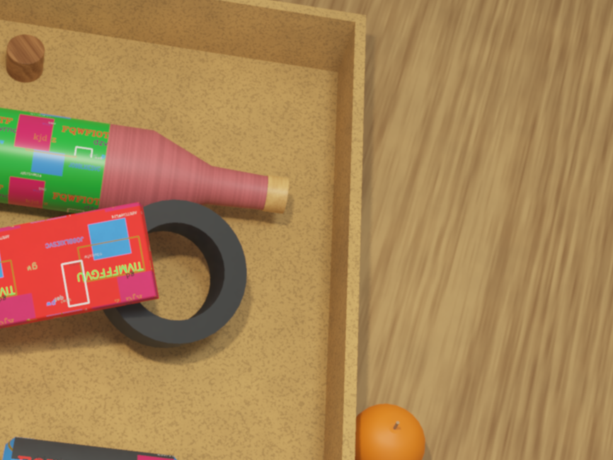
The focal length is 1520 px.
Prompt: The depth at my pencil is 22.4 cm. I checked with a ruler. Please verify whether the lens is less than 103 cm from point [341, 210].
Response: nope

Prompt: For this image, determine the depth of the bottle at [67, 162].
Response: around 120 cm

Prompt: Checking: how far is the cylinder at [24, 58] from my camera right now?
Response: around 129.9 cm

